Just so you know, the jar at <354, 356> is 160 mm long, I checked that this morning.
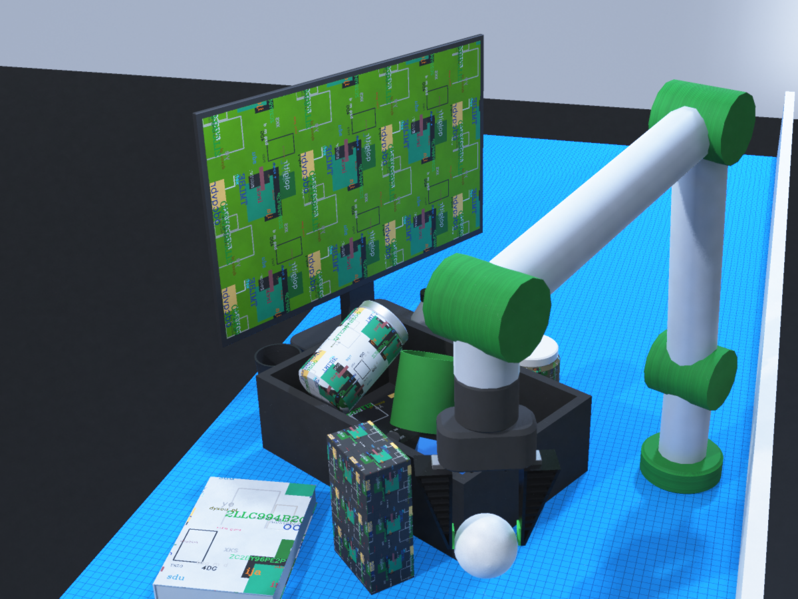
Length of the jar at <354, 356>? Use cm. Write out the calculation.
Real span = 16.0 cm (your figure)
There's nothing to calculate: the length is 16.0 cm.
